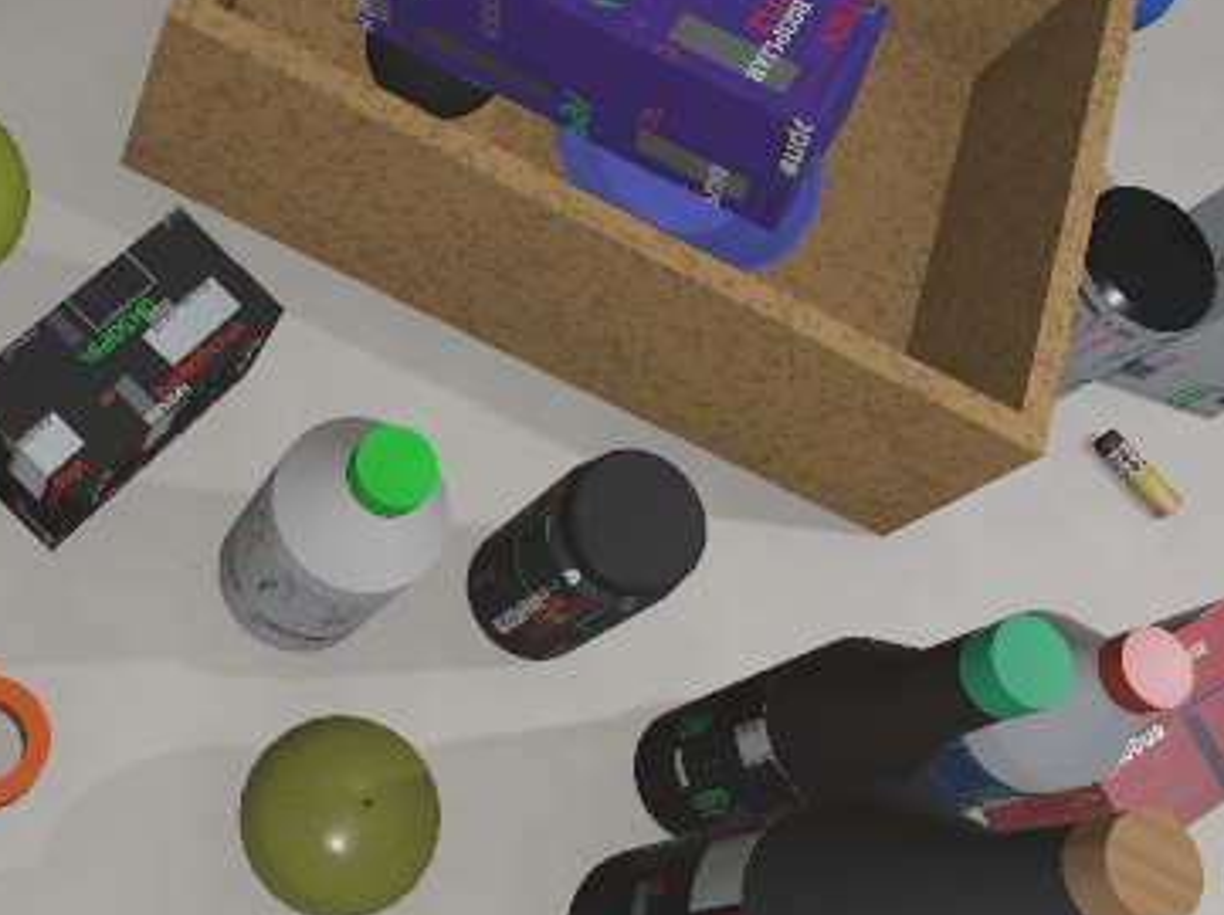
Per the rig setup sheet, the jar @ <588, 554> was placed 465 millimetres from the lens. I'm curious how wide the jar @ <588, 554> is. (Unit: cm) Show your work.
Distance ≈ 46.5 cm (as stated)
Edges: (543, 492), (628, 619)
Span in the image = √((628 - 543)² + (619 - 492)²) = 153 px
Focal length ≈ 1670 px
Real span = distance · span in the image / focal length = 46.5 · 153 / 1670 = 4.3 cm
